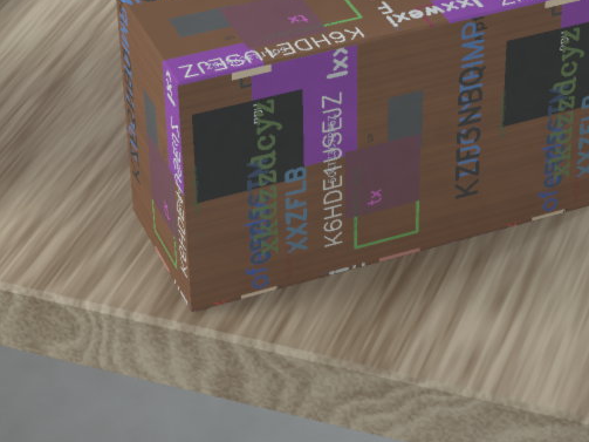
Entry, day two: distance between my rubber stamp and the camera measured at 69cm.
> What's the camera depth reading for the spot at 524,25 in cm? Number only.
64.6
